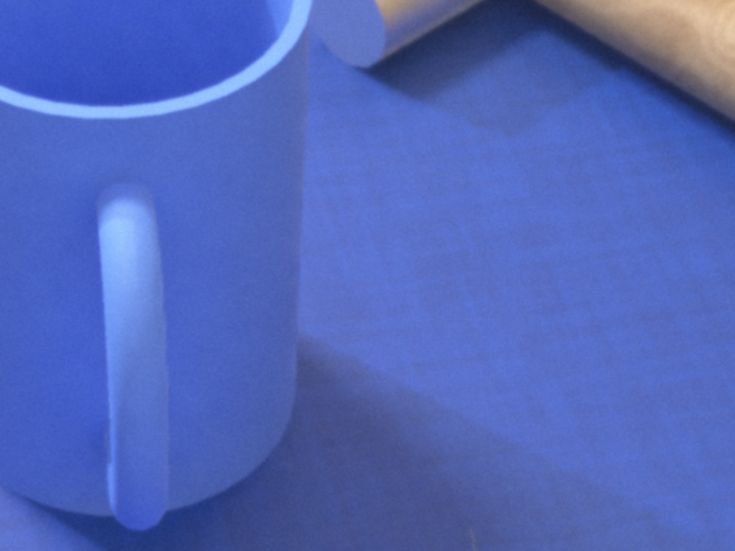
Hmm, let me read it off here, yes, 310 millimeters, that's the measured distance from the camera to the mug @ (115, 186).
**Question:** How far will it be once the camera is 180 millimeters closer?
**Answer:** 130 millimeters

